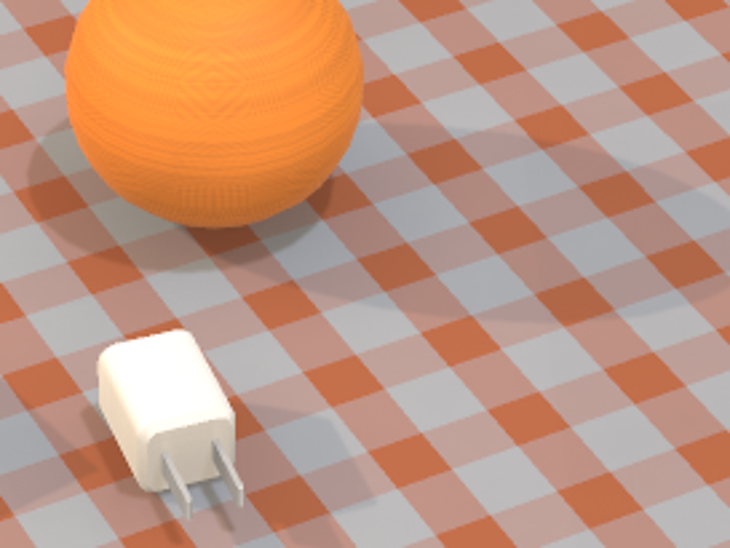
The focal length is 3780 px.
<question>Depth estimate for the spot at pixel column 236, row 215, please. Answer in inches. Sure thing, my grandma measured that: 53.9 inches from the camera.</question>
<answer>53.9</answer>
